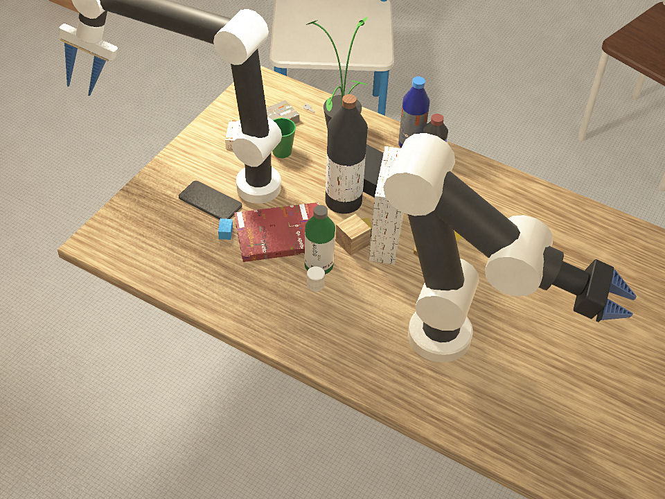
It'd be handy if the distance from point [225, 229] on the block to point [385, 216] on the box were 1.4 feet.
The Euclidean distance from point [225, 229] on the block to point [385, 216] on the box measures 1.2 feet.
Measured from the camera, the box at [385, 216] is 7 feet away.
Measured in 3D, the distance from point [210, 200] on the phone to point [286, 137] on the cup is 0.8 feet.
